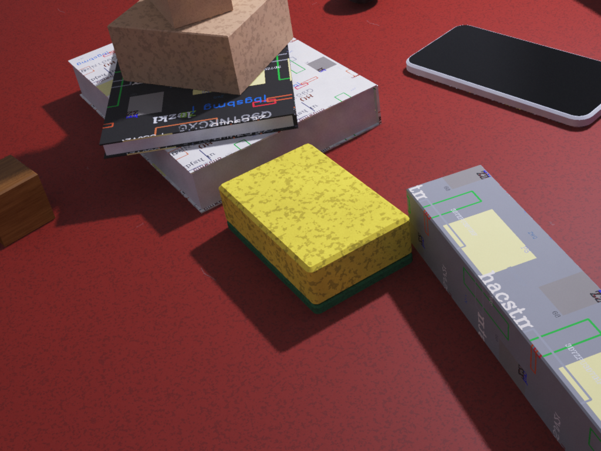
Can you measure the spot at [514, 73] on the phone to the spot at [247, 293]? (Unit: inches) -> approximately 10.1 in
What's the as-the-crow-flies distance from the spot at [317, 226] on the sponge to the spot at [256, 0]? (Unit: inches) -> approximately 7.4 in
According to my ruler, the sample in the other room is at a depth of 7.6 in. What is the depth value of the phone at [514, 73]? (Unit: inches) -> approximately 23.2 in
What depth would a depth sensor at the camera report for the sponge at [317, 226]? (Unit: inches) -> approximately 17.7 in
